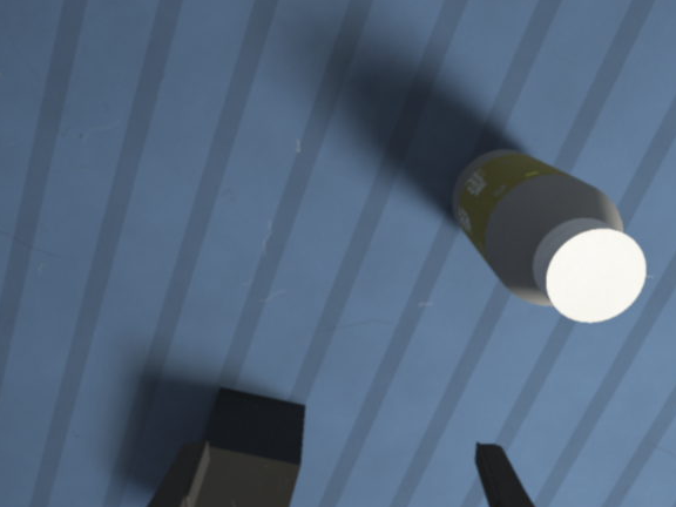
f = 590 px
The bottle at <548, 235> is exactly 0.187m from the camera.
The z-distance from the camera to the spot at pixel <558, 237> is 0.181m.
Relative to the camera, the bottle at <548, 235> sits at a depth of 0.187m.
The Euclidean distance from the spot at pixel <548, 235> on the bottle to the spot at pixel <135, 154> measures 0.185m.
